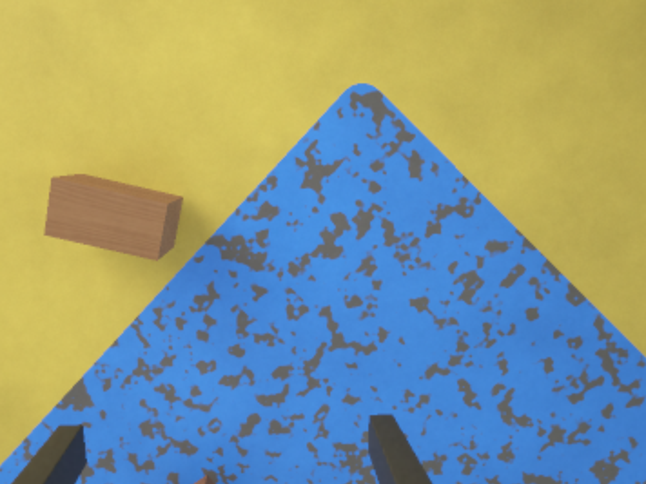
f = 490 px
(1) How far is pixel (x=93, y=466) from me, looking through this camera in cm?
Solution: 27 centimeters
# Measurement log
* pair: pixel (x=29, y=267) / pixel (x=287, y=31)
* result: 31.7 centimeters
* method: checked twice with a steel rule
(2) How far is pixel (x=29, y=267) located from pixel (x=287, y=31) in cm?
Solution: 31.7 centimeters
